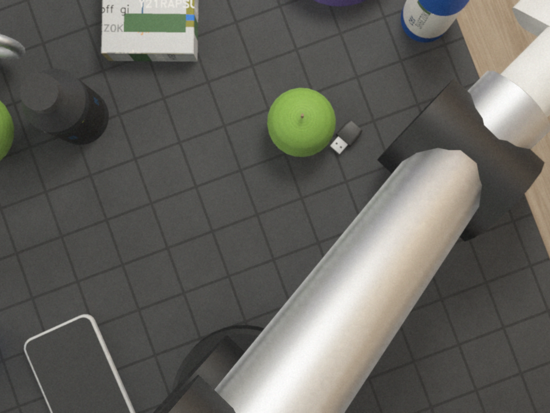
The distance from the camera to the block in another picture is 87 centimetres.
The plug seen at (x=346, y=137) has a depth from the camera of 64.3 centimetres.
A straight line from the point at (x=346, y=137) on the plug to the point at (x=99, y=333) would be 29.1 centimetres long.
